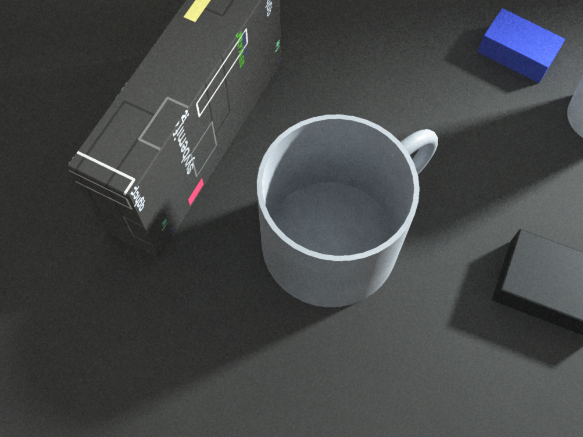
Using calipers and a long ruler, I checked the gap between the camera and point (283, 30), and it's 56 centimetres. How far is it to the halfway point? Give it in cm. 28 centimetres
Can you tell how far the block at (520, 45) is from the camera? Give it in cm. About 53.1 centimetres
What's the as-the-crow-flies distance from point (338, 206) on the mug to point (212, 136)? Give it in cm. About 9.7 centimetres
